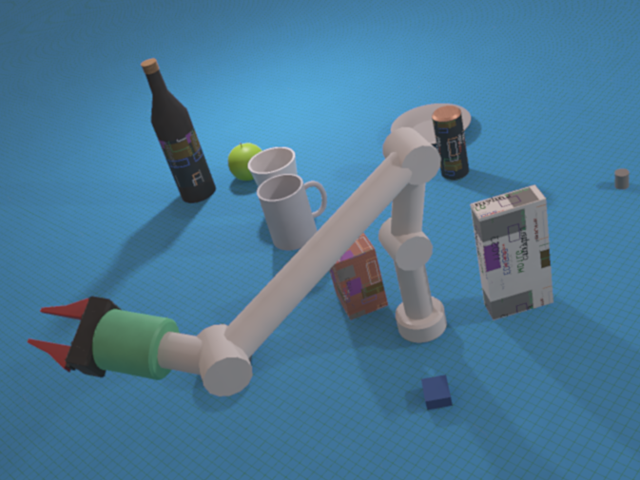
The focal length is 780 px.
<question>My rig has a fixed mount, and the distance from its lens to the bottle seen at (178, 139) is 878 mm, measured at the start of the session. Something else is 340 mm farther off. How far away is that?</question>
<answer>1218 mm</answer>
